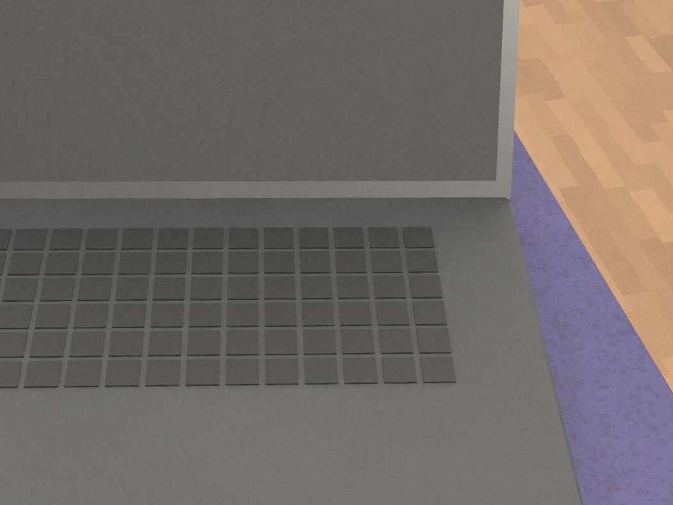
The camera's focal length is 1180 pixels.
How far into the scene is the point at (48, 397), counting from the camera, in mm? The depth at the point at (48, 397) is 554 mm.
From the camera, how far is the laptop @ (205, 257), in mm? The laptop @ (205, 257) sits 626 mm from the camera.
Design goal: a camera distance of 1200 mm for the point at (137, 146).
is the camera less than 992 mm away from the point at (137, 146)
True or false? True
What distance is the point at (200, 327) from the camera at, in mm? The point at (200, 327) is at a depth of 590 mm.
